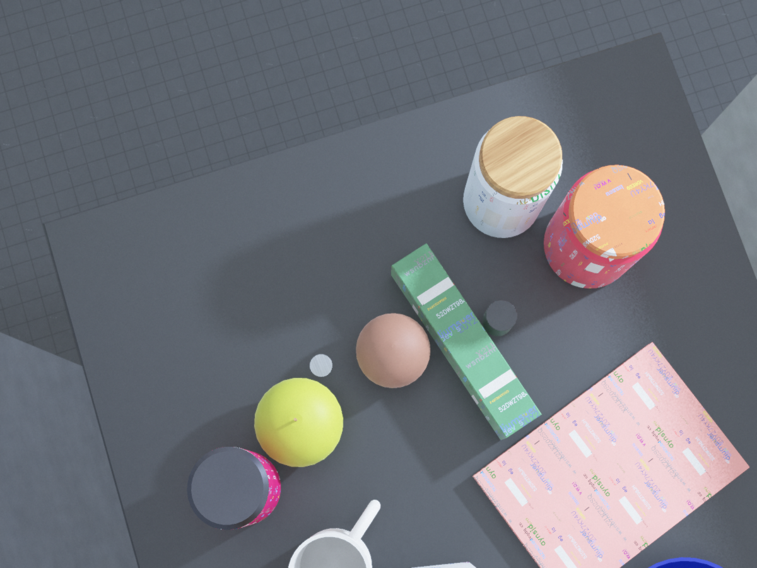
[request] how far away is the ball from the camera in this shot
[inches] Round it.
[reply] 39
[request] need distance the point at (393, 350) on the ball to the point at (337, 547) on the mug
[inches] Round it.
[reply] 7
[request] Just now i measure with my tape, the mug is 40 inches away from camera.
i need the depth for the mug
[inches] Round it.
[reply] 40
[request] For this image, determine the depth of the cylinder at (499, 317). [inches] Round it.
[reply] 40
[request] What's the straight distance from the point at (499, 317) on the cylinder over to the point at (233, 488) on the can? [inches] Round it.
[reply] 11
